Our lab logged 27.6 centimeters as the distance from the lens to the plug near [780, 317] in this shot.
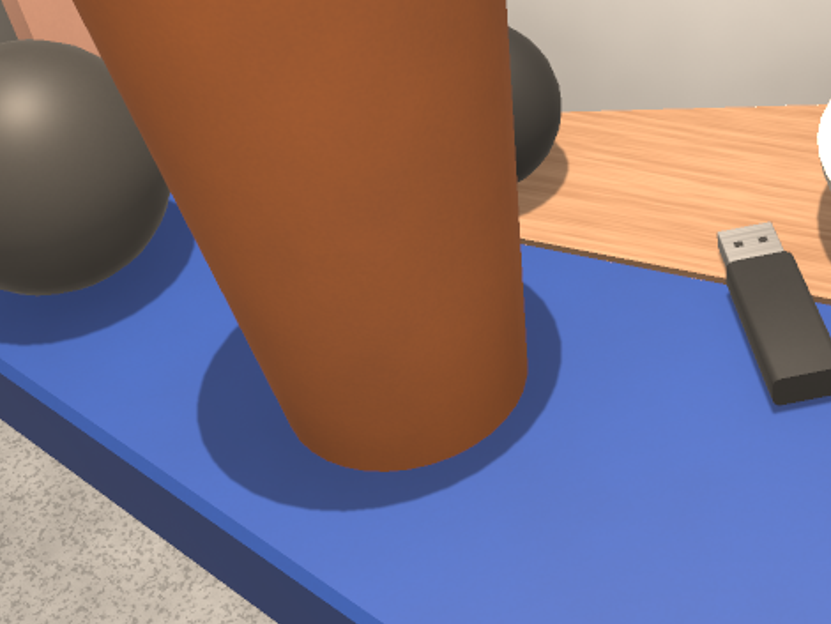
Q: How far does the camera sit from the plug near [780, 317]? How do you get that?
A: Distance from the camera = 27.6 cm, as given
No estimate is needed, so the answer is 27.6 cm.
